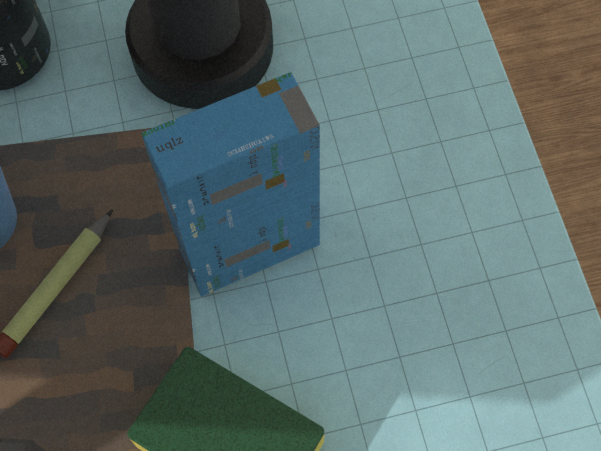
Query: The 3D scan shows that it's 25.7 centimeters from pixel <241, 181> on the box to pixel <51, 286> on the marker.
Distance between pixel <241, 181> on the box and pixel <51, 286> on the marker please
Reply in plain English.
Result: I get 25.7 centimeters.
